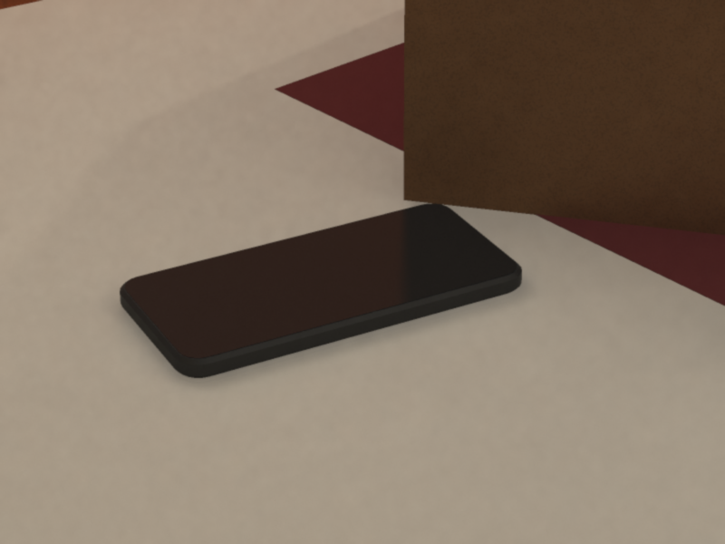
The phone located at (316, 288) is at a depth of 773mm.
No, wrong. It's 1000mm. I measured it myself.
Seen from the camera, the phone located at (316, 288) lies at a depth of 1000mm.
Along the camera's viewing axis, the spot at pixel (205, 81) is 1245mm out.
